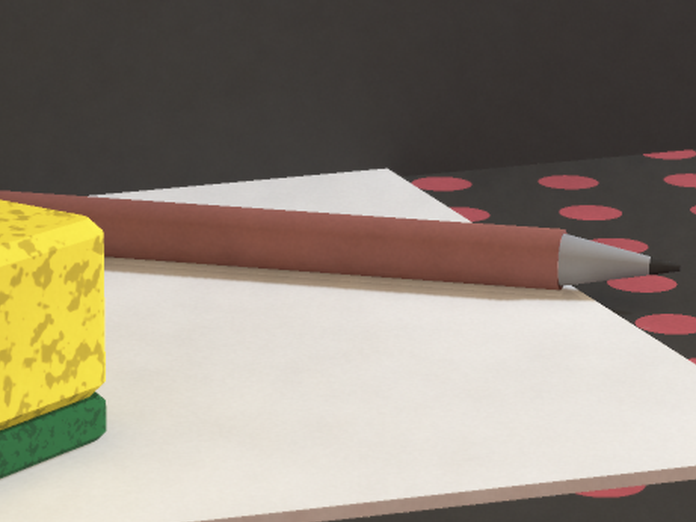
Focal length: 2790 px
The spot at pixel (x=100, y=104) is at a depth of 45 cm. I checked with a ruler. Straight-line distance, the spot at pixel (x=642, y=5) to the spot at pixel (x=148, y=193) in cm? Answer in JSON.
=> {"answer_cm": 9.6}
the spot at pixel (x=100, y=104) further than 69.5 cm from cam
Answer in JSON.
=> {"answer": false}
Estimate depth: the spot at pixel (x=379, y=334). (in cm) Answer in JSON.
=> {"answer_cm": 37.7}
